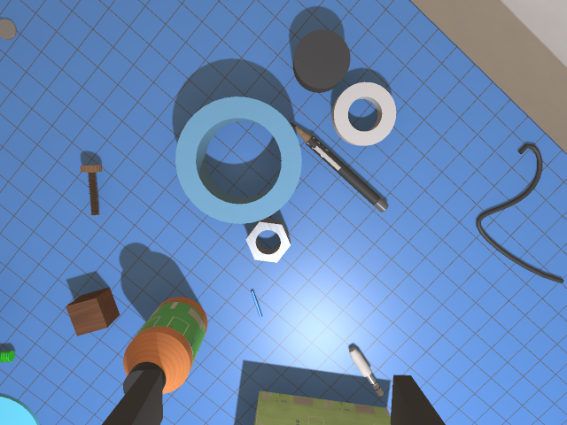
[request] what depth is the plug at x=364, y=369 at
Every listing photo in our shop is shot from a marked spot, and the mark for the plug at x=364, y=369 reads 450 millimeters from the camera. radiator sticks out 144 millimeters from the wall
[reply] 450 millimeters
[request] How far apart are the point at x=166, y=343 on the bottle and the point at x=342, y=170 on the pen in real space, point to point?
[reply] ~228 millimeters
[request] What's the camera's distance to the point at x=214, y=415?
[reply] ~472 millimeters
